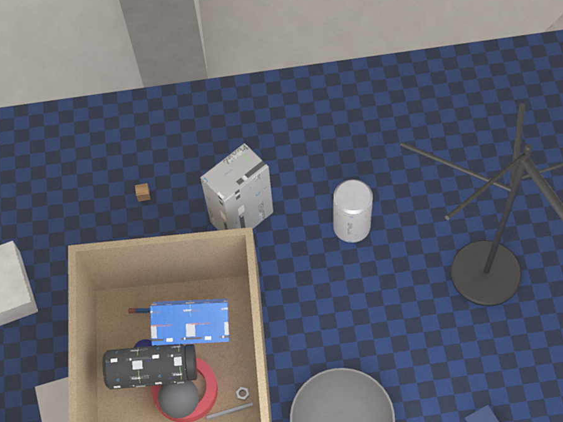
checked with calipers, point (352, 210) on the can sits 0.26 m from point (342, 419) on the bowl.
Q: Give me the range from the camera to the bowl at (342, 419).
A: Roughly 1.3 m
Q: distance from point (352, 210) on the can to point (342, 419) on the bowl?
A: 0.26 m
